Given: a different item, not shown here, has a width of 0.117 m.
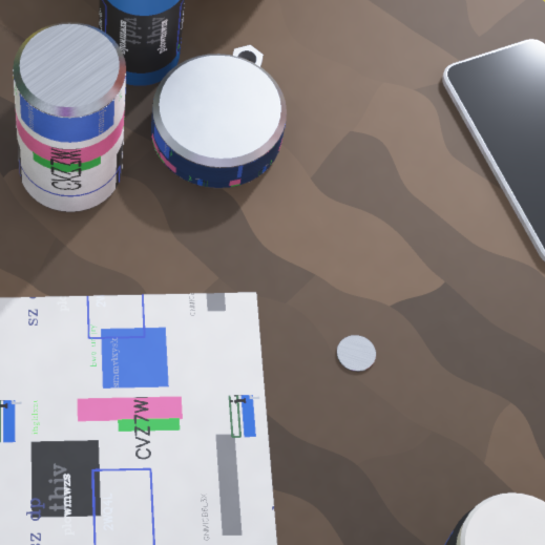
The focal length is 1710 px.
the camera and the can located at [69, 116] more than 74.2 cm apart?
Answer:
yes
